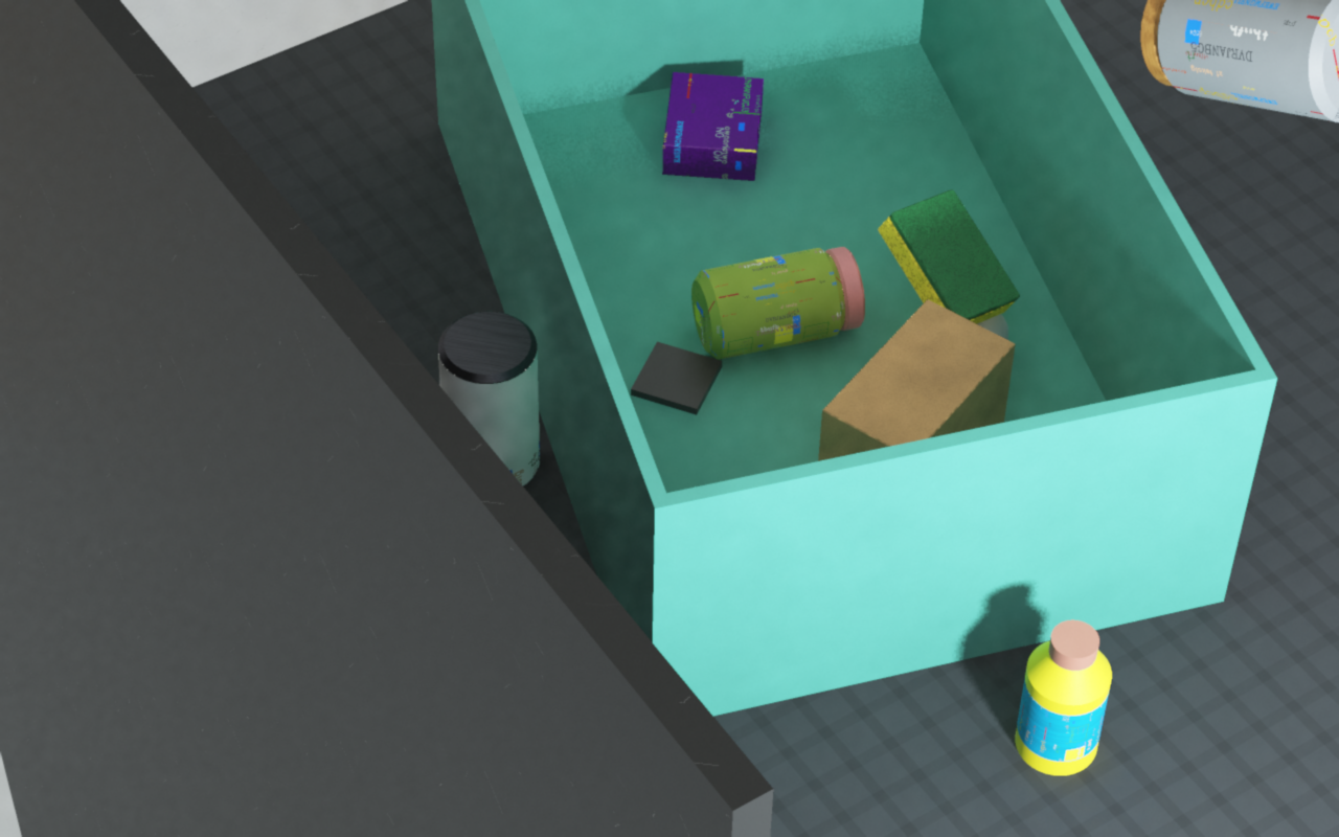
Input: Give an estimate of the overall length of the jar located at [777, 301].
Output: approximately 0.12 meters
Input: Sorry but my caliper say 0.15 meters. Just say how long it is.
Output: 0.15 meters
